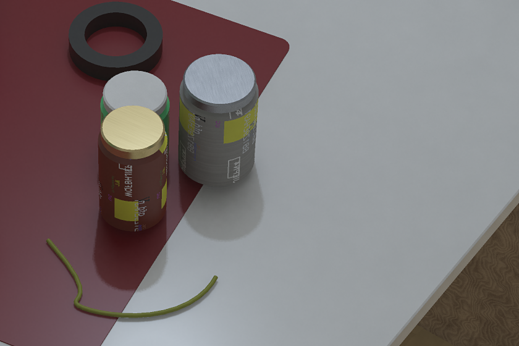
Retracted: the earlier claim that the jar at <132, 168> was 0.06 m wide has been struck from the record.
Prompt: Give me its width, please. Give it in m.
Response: 0.08

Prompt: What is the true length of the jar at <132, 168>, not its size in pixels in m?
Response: 0.15

